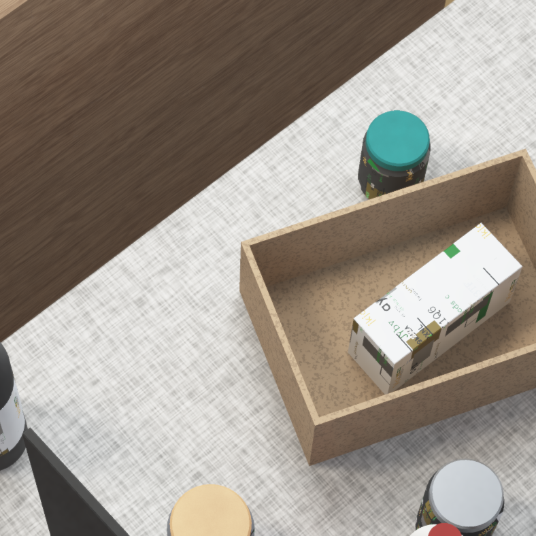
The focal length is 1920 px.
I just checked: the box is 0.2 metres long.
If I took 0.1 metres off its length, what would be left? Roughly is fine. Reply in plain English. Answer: It works out to 0.1 metres.
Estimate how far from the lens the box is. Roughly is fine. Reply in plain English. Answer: The depth is 2 metres.
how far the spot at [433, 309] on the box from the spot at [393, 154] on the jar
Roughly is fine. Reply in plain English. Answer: I get 0.2 metres.
